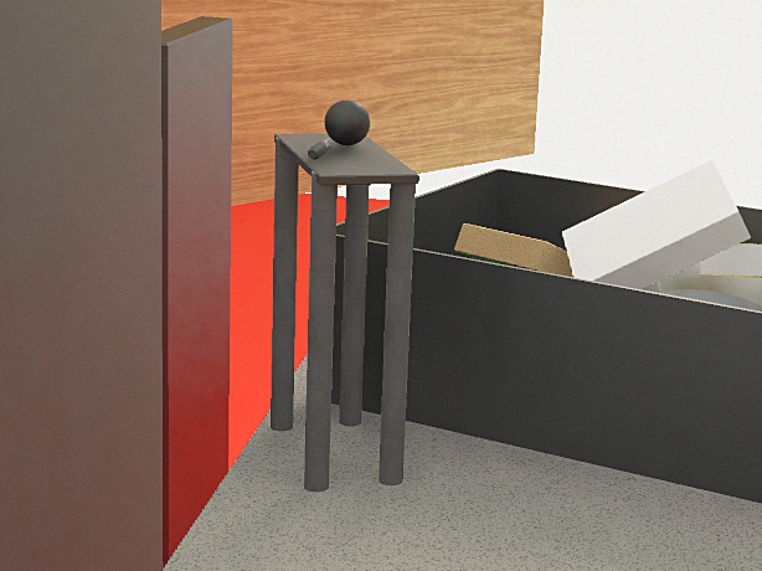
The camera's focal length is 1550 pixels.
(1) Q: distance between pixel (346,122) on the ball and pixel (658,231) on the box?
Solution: about 0.33 m
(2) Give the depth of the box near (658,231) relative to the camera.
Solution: about 1.48 m
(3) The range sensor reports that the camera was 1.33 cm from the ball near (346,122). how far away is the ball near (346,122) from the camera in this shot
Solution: Roughly 1.33 m. The 1.33 cm figure must have the wrong number or unit.
